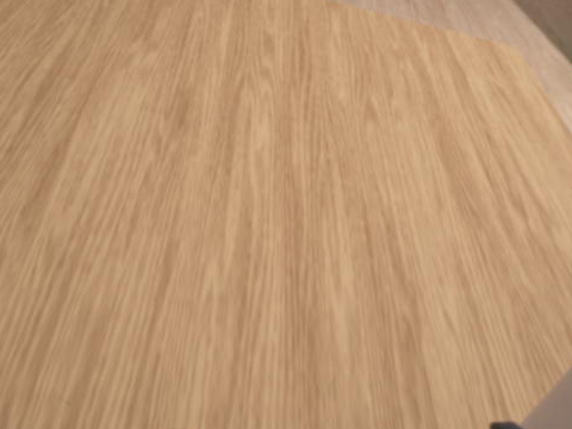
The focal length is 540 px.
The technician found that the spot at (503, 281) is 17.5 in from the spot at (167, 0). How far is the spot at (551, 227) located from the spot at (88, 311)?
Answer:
14.9 in
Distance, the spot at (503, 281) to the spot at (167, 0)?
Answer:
17.5 in
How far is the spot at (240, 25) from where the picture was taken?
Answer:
23.1 in
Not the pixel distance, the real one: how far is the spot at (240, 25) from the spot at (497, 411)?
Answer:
17.7 in
